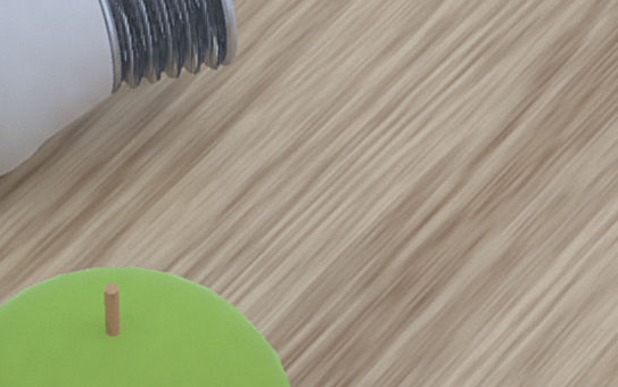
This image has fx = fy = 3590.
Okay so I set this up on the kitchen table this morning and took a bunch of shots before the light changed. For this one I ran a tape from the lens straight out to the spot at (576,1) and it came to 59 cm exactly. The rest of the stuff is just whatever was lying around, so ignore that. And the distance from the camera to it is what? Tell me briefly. It's 59 cm away.
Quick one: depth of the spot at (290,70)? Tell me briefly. It's 57.7 cm away.
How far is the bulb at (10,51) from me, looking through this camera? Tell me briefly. The depth is 53.4 cm.
